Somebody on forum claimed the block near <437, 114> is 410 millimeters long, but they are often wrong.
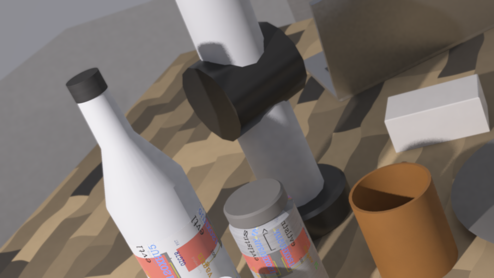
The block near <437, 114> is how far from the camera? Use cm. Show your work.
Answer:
Real span ≈ 11.8 cm
Endpoints: (387, 128), (486, 102)
Span in the image = sqrt((486 - 387)^2 + (128 - 102)^2) = 102 px
Focal length ≈ 720 px
Depth = focal length * real span / span in the image = 720 * 11.8 / 102 = 83.3 cm
